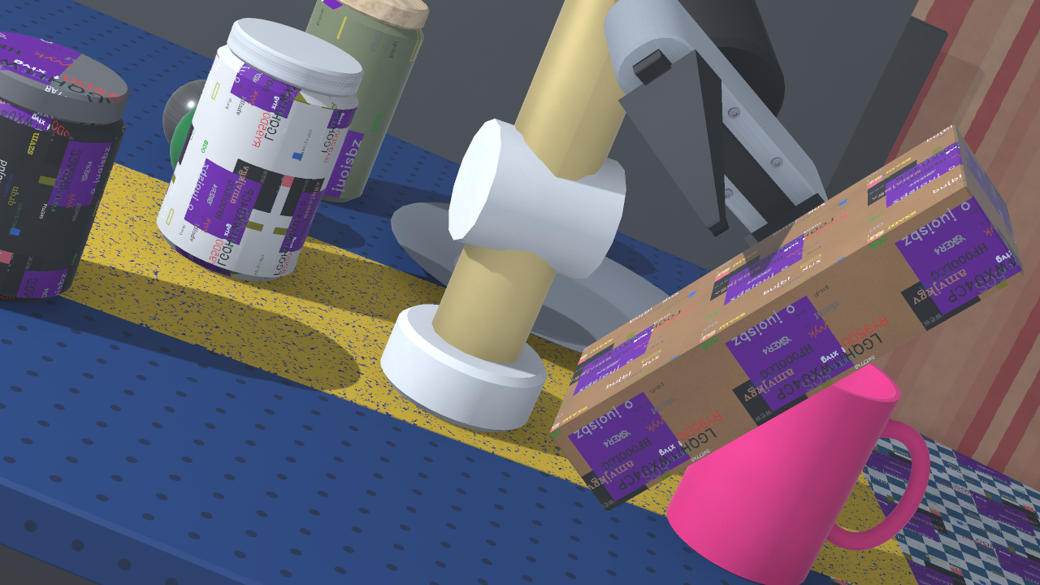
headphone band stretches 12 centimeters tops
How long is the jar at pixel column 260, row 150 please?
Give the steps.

Distance from the camera ≈ 100.6 cm
Edge pixels: (213, 271), (305, 32)
Apparent size = √((305 − 213)² + (271 − 32)²) = 256 px
Focal length ≈ 1730 px
Physical size = distance from the camera × apparent size ÷ focal length = 100.6 × 256 ÷ 1730 = 14.9 cm
